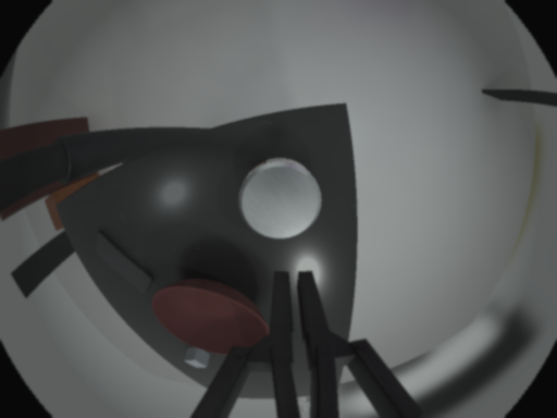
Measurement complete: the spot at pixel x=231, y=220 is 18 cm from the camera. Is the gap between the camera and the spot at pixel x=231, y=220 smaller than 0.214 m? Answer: yes
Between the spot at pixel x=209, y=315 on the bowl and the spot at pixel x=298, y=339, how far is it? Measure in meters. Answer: 0.15
